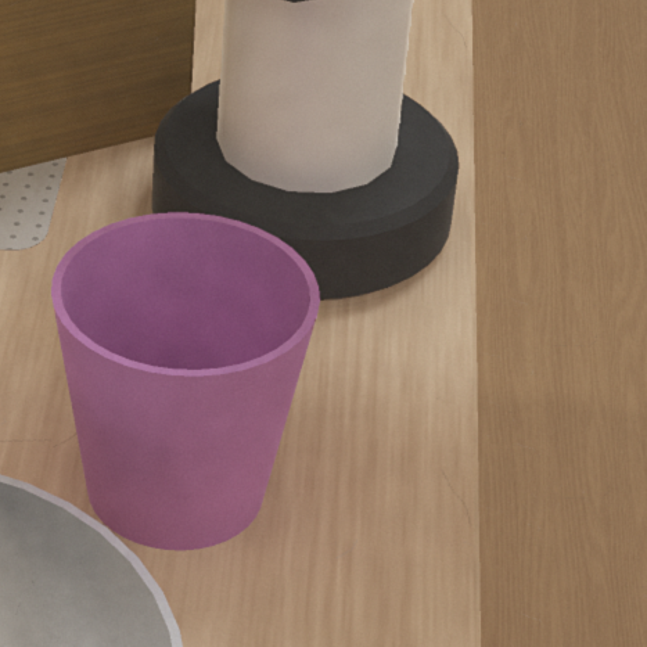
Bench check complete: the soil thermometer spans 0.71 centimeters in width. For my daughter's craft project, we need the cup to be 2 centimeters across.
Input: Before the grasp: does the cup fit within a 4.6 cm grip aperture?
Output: No.
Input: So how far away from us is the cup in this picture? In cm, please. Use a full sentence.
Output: The depth of the cup is 69.5 cm.
